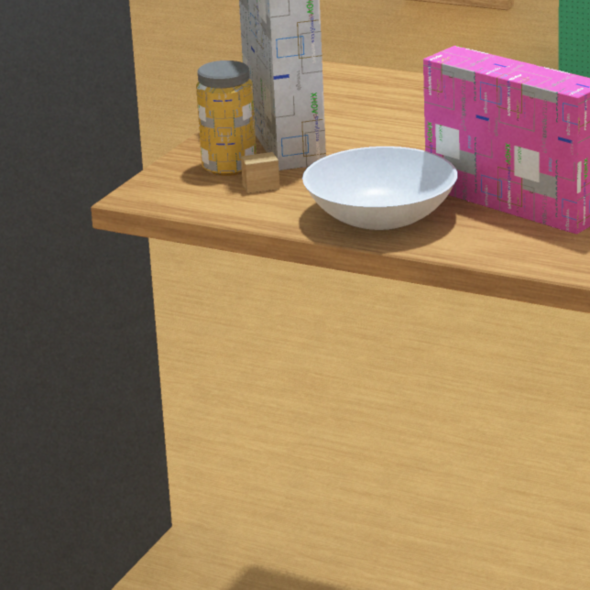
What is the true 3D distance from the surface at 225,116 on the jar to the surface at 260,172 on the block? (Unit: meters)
0.08 m
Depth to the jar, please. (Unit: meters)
2.24 m
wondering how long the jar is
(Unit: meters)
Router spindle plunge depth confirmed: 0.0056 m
0.14 m
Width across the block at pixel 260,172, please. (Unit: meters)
0.04 m
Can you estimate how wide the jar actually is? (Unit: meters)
0.07 m
